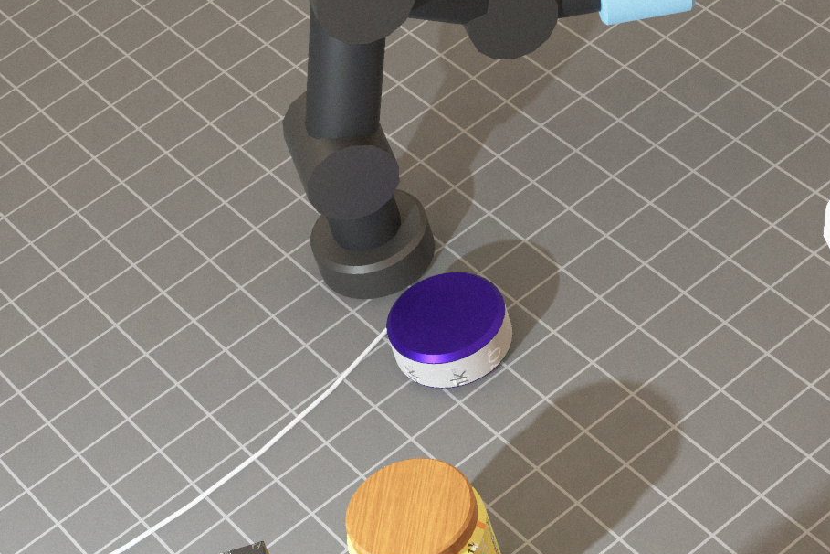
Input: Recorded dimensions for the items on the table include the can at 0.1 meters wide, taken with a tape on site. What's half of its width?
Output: 0.05 meters
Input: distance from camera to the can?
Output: Around 1.9 meters
